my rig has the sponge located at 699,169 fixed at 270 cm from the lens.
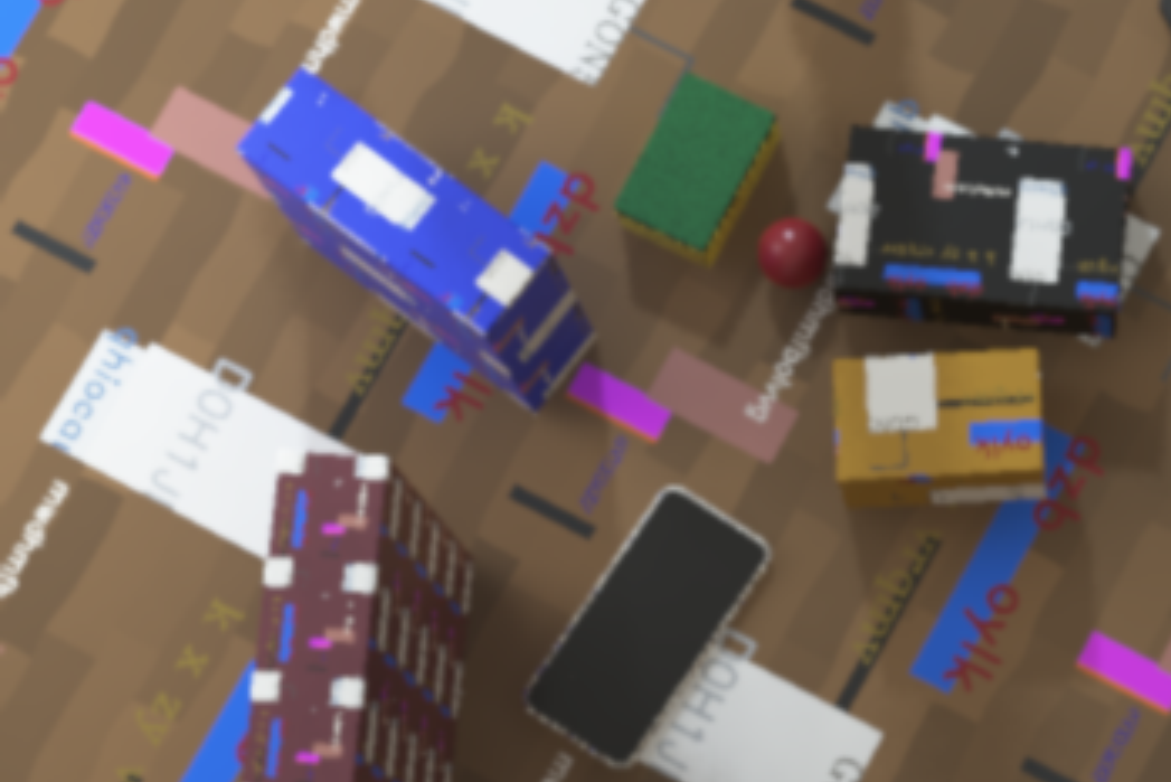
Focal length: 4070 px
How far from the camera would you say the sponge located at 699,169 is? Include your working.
Depth = 270.0 cm (from the question)
There's nothing to calculate: the depth is 270.0 cm.
